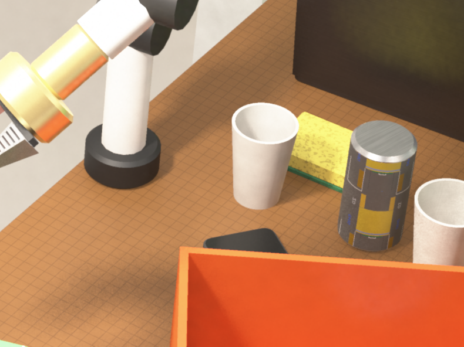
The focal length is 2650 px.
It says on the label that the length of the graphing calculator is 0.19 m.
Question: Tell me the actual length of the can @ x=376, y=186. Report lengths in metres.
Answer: I'd say 0.13 m.

